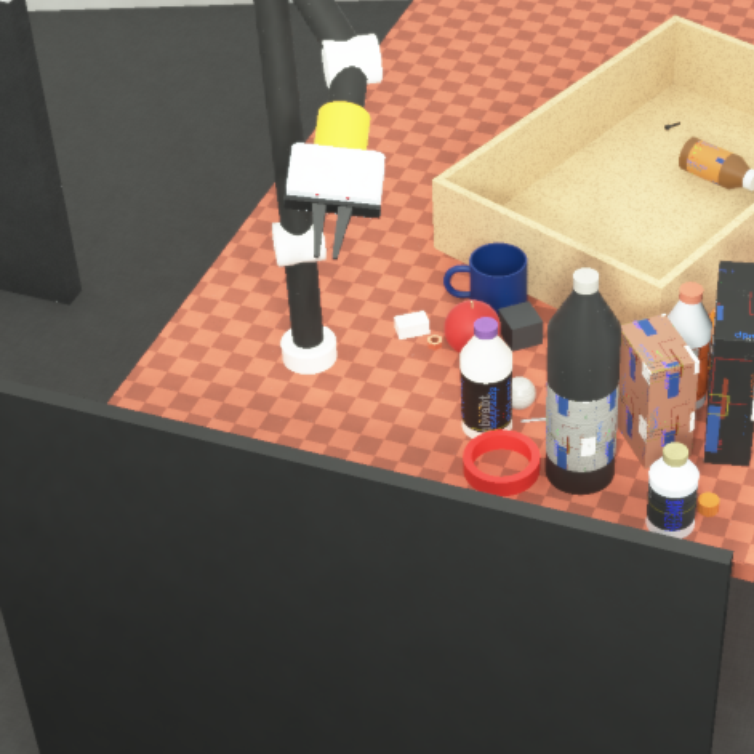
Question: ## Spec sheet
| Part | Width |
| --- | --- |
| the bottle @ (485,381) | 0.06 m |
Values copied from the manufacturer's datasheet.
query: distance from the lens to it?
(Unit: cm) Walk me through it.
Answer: True size ≈ 6.0 cm (your figure)
Opposite edges: (461, 377), (511, 377)
Apparent size = 511 − 461 = 50 px
Focal length ≈ 1830 px
Depth = focal length × true size ÷ apparent size = 1830 × 6.0 ÷ 50 = 219.6 cm
